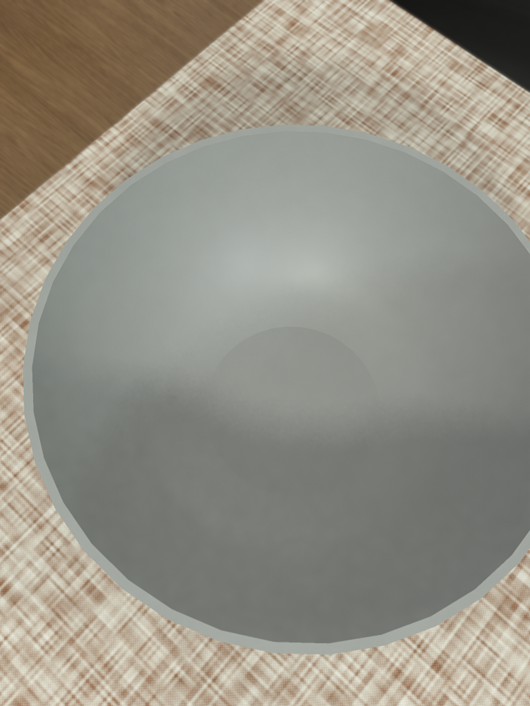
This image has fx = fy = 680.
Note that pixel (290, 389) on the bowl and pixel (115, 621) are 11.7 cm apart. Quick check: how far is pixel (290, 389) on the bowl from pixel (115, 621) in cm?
11.7 cm

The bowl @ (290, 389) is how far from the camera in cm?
29.5 cm

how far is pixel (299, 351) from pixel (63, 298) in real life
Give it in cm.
10.7 cm

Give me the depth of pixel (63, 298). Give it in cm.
24.3 cm

